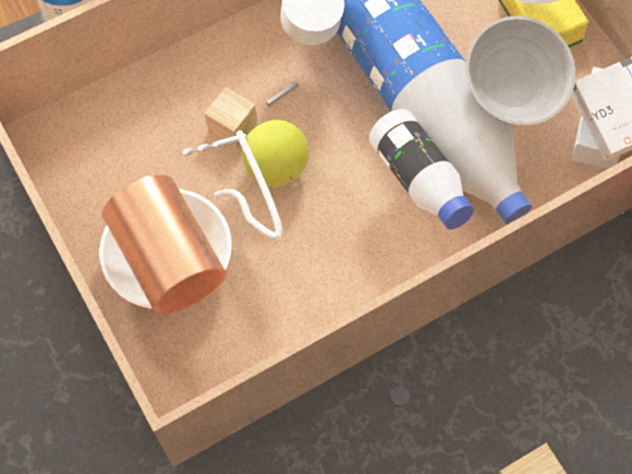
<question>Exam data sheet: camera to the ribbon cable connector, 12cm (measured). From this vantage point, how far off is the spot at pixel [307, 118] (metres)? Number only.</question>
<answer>1.281</answer>
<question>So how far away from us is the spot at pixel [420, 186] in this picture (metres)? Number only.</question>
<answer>1.138</answer>
